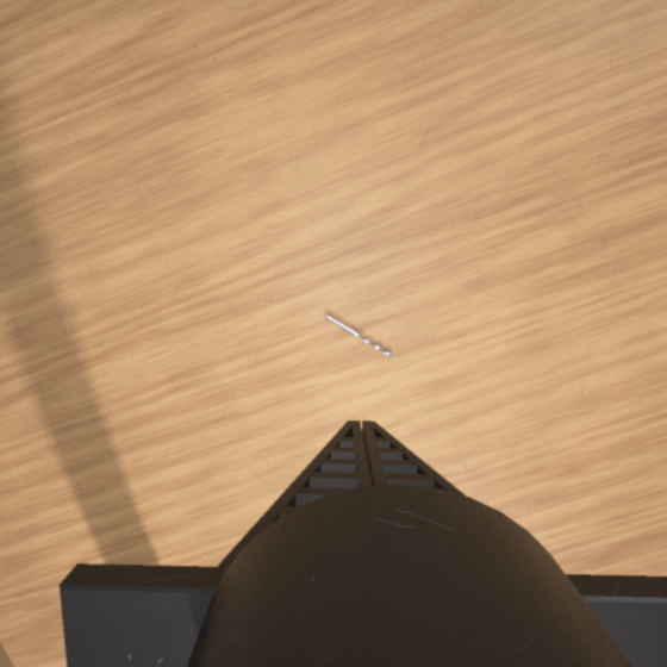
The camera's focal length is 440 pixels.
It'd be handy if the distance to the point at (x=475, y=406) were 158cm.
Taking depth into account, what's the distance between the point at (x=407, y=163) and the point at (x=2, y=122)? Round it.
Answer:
29cm.
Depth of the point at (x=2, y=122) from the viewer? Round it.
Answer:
32cm.
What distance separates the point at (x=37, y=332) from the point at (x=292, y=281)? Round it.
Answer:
20cm.
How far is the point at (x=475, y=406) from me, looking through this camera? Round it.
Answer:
34cm.
